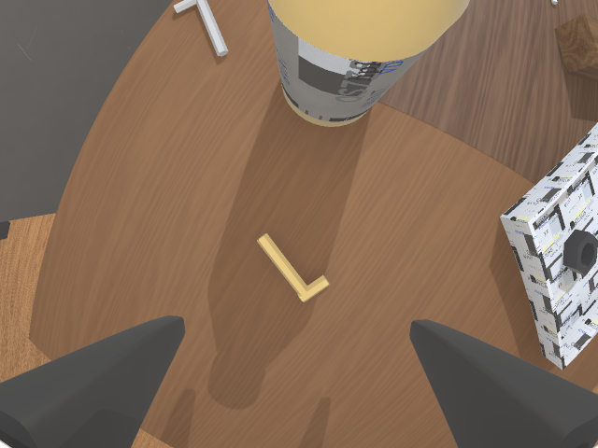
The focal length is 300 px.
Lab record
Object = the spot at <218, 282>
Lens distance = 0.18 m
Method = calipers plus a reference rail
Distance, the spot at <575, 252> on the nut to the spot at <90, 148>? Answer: 0.364 m
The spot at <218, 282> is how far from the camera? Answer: 0.18 m
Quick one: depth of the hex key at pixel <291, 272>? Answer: 0.172 m
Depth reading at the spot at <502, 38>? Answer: 0.157 m
